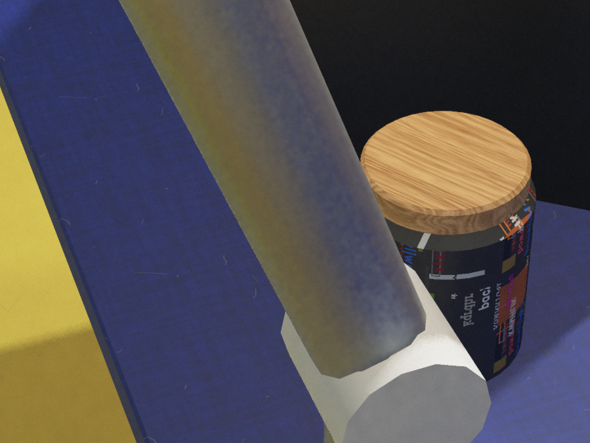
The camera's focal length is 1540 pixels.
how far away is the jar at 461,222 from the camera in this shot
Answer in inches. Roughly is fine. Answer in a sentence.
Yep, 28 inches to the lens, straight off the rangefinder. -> Measured from the camera, the jar at 461,222 is 28 inches away.
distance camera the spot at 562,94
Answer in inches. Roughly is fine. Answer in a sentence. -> The range from the camera to the spot at 562,94 is 33 inches.
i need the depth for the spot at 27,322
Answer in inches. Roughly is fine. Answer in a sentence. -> The distance between the lens and the spot at 27,322 is 71 inches.
